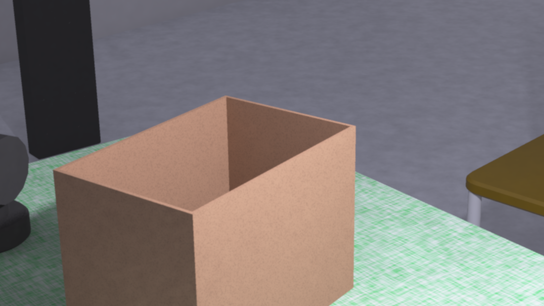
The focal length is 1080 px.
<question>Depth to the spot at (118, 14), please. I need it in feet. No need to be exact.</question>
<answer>16 ft</answer>
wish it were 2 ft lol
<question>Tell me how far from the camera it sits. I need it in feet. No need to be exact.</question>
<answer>16 ft</answer>
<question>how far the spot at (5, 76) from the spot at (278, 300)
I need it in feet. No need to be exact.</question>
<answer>11 ft</answer>
